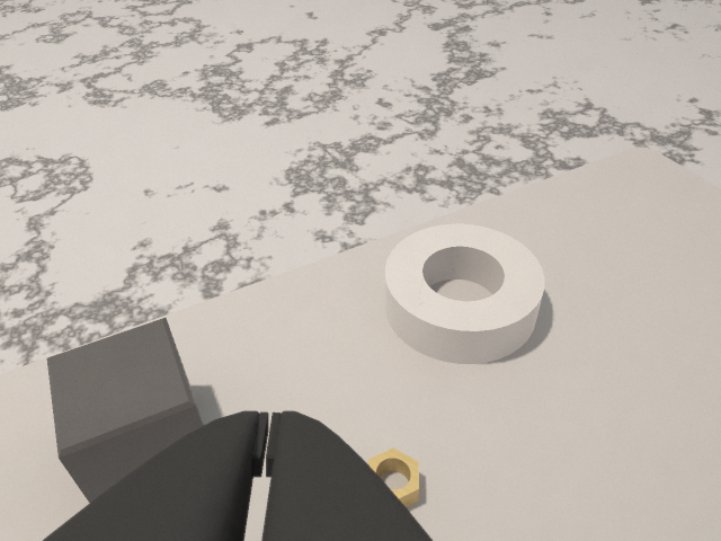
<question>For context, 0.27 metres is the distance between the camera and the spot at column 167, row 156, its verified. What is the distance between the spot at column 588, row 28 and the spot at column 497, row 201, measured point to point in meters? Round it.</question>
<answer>About 0.18 metres.</answer>
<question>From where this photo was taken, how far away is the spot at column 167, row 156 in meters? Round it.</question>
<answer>0.27 metres.</answer>
